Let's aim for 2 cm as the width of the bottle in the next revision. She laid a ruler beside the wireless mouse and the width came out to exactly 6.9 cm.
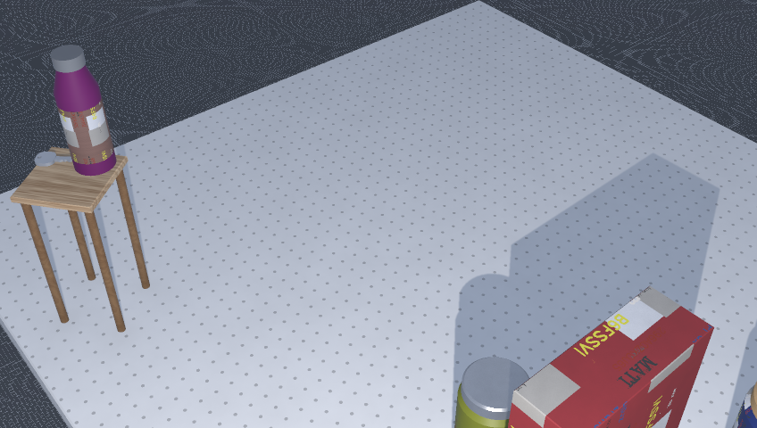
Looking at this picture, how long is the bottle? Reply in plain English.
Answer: About 13.5 cm.
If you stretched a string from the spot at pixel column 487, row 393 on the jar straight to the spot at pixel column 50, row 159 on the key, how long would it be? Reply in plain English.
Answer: My estimate is 51.6 cm.
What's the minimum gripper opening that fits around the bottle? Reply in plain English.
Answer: Maybe 4.2 cm.
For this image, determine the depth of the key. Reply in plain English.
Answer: It's about 92.8 cm away.
